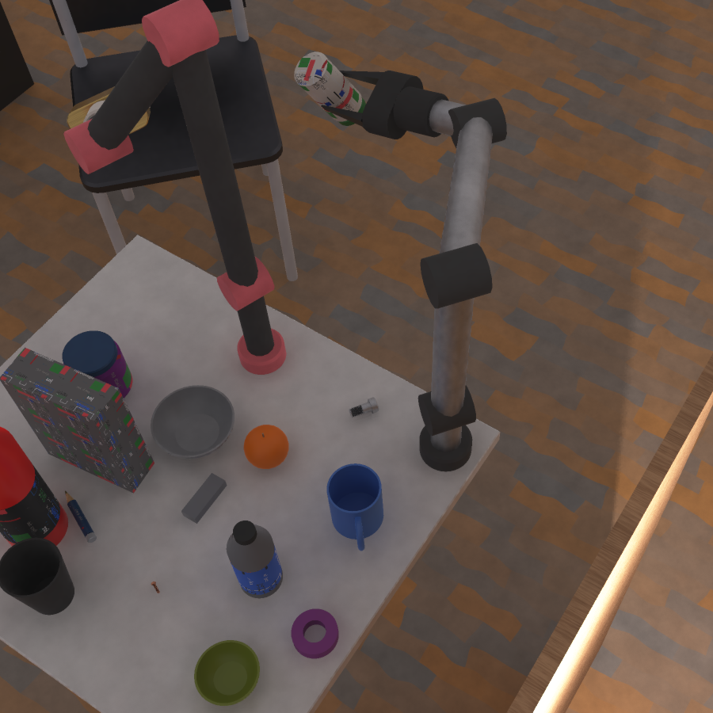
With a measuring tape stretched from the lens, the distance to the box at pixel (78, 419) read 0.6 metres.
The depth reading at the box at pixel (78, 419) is 0.6 metres.
